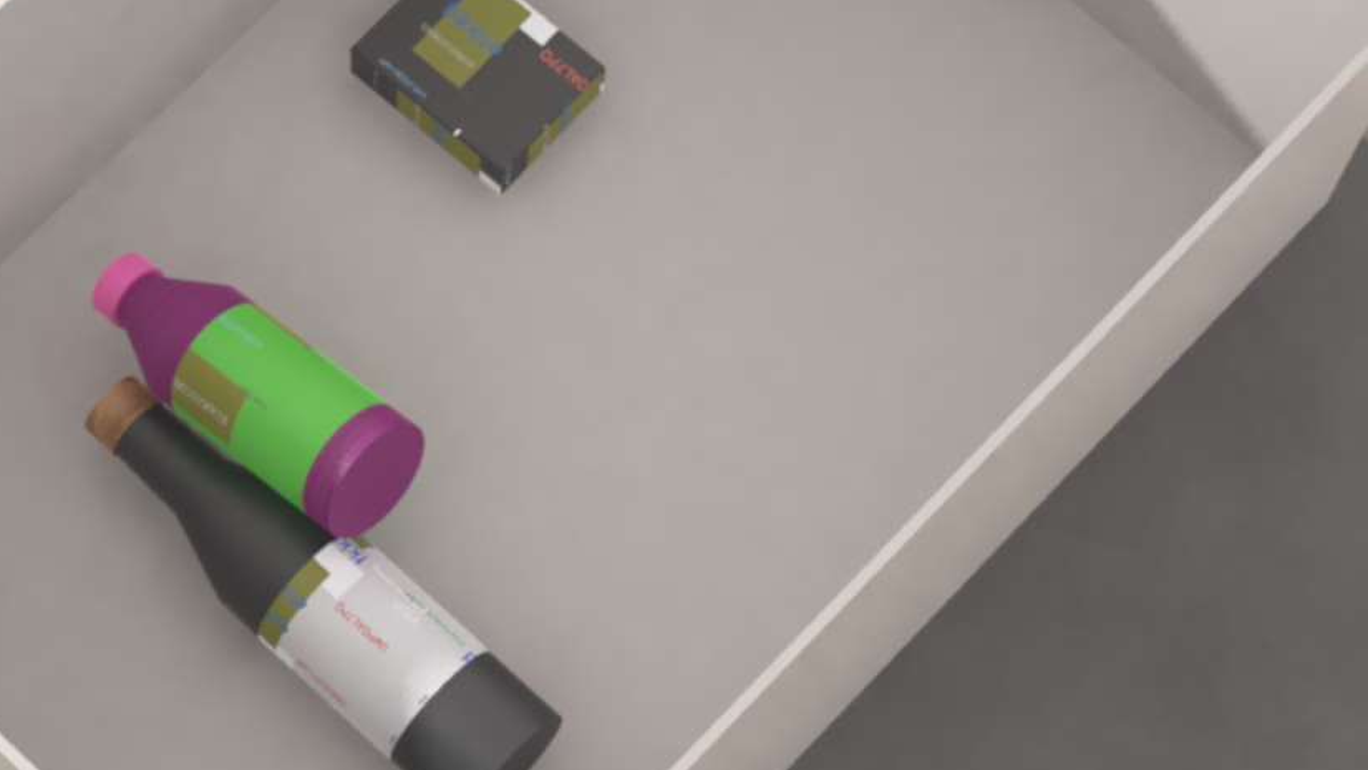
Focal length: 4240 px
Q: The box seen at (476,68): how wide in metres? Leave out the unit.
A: 0.09
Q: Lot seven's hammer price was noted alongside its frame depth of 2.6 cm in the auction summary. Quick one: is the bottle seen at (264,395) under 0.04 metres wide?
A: nope
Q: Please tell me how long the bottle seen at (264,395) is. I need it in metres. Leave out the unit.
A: 0.16
